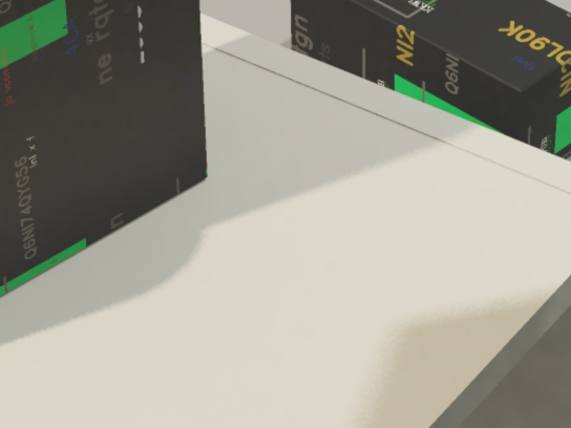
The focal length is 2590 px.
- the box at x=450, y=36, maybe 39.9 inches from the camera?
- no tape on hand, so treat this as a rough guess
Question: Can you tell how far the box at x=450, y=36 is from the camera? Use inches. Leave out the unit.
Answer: 45.2

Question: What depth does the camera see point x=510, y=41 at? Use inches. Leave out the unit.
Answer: 45.1

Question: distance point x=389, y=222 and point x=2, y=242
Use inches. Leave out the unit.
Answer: 4.9

